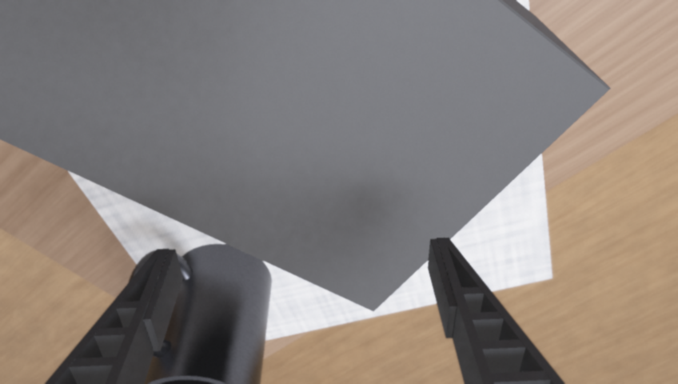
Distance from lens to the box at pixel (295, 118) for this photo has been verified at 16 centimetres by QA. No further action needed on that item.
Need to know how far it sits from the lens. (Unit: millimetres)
160 millimetres
